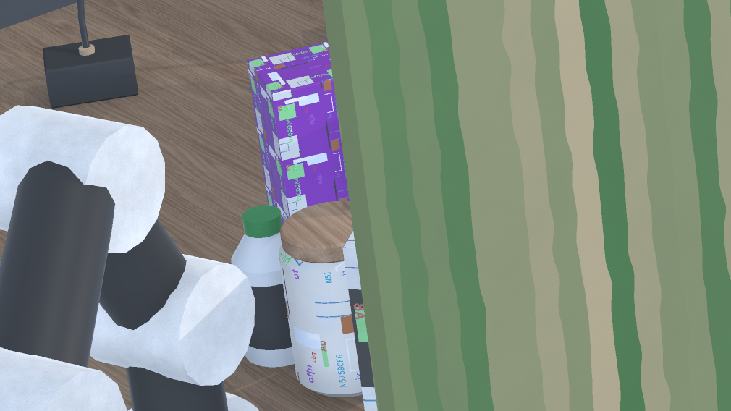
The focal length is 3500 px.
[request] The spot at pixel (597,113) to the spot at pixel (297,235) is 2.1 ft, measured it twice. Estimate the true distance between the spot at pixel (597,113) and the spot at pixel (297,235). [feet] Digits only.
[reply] 2.1
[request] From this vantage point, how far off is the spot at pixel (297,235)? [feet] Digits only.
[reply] 8.7
